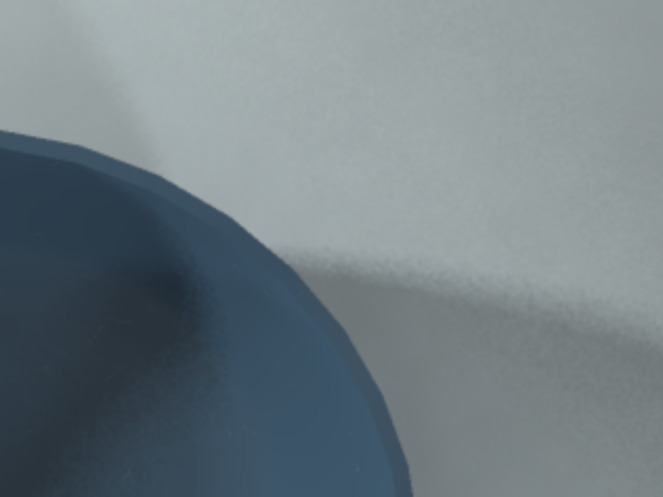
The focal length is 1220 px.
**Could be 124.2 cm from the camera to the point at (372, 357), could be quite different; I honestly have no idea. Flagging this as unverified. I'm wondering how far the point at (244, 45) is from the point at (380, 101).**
Close to 2.9 cm.

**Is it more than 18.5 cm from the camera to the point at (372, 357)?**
Yes

